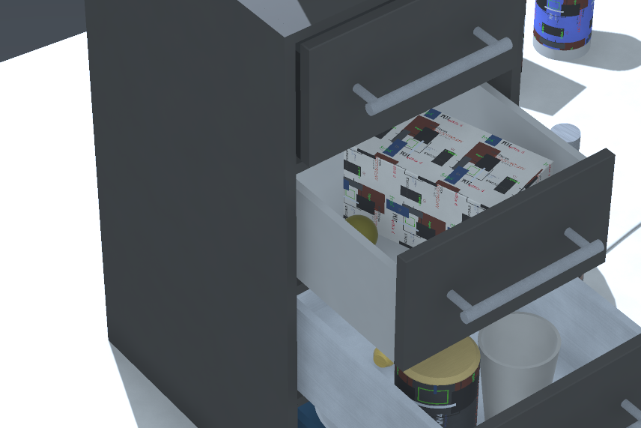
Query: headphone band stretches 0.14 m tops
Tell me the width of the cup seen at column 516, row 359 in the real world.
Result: Just about 0.07 m.
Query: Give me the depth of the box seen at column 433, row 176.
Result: 2.25 m or so.
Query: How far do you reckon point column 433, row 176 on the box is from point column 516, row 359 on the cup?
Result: Roughly 0.19 m in a straight line.
